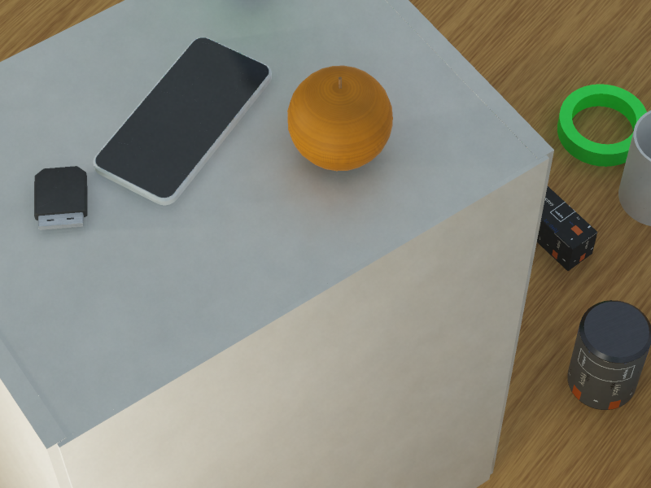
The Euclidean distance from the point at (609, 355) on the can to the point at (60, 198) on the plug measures 0.668 m.
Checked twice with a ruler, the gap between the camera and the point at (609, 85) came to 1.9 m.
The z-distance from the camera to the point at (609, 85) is 1.9 m.
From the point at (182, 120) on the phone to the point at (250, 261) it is 0.133 m.
